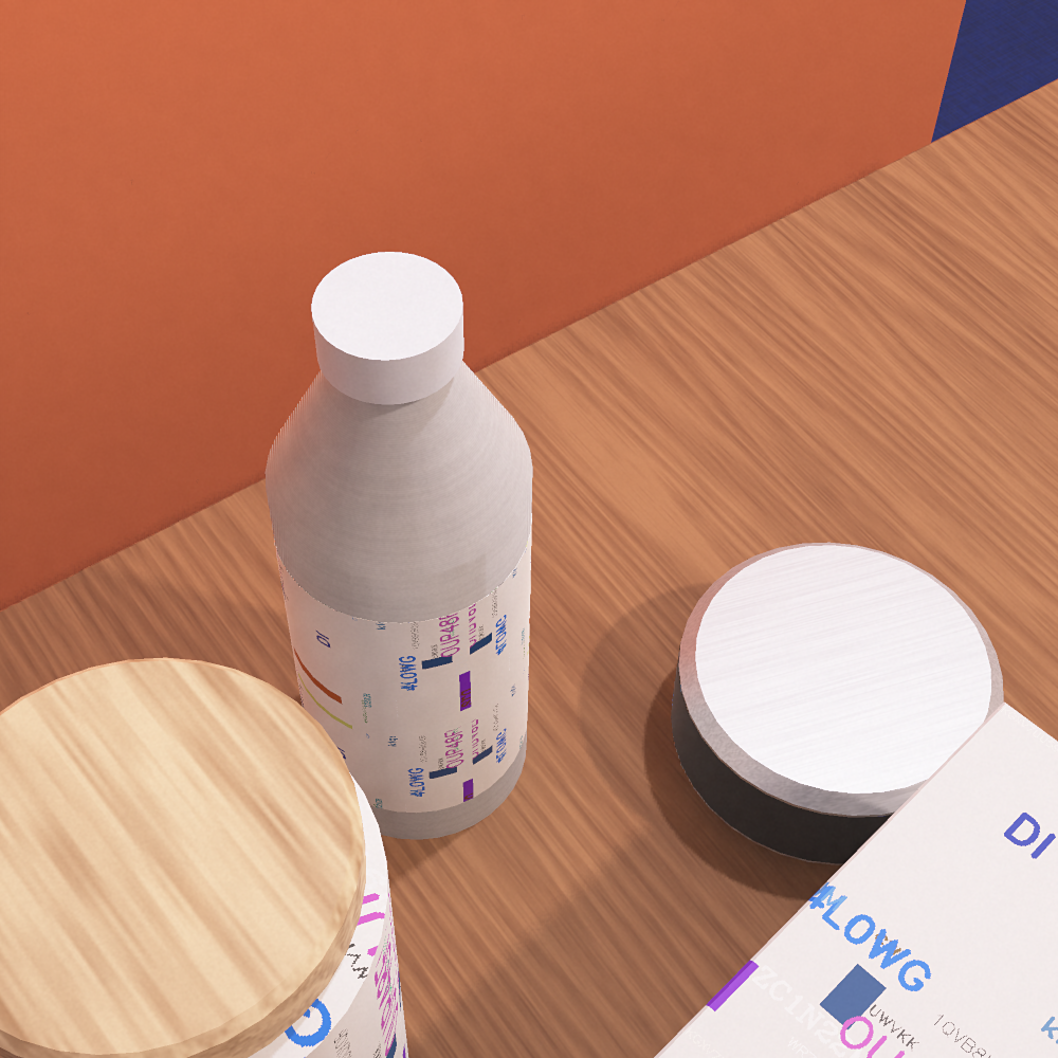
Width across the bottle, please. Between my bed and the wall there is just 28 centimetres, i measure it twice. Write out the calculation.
Distance ~ 39.5 cm
Opposite edges: (275, 545), (530, 545)
Size in pixels = 530 - 275 = 255 px
Focal length ~ 1770 px
Real size = distance * size in pixels / focal length = 39.5 * 255 / 1770 = 5.7 cm
